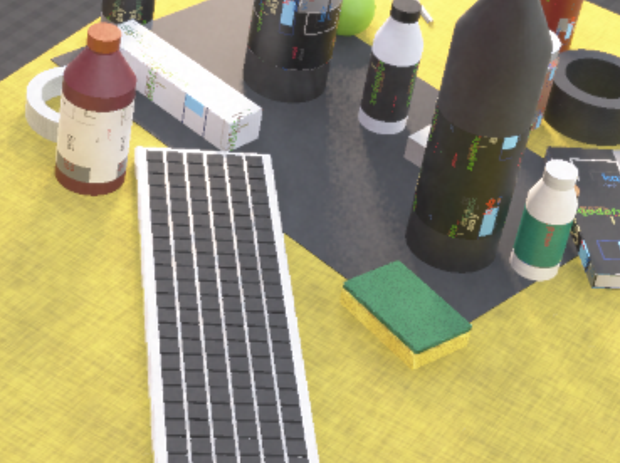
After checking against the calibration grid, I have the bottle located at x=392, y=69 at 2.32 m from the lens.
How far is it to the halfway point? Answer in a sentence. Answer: Going by the figure you gave, it's 1.16 m.
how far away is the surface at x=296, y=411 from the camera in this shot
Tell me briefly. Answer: 1.92 m.
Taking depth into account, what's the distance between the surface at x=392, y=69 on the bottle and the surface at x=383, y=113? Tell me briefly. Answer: 0.07 m
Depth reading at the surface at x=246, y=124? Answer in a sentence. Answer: The depth is 2.29 m.
